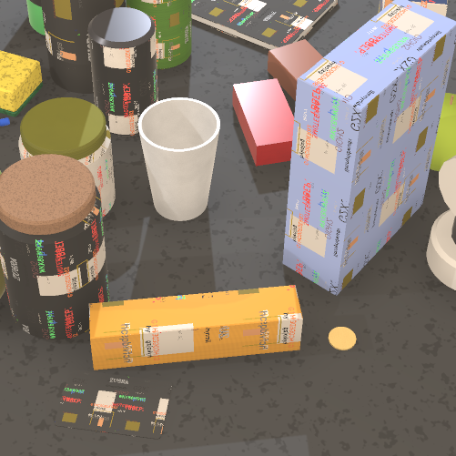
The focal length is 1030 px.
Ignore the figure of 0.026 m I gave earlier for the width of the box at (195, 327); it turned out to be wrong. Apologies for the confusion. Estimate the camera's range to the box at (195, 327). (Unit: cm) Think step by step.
True size ≈ 5.5 cm
Edge pixels: (193, 294), (199, 359)
Apparent size = √((199 - 193)² + (359 - 294)²) = 65 px
Depth = focal length × true size / apparent size = 1030 × 5.5 / 65 = 87.2 cm
